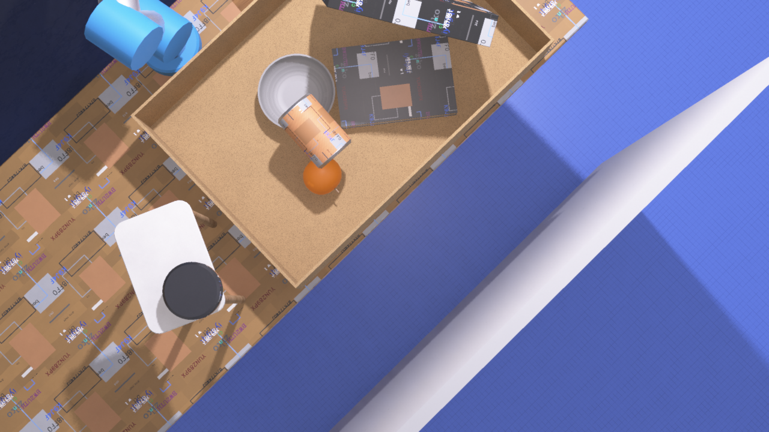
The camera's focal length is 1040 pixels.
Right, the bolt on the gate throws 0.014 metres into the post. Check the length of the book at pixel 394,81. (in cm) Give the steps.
Distance ≈ 183.8 cm
Opposite edges: (336, 88), (452, 74)
Apparent span = √((452 - 336)² + (88 - 74)²) = 117 px
True span = distance × apparent span / focal length = 183.8 × 117 / 1040 = 20.7 cm
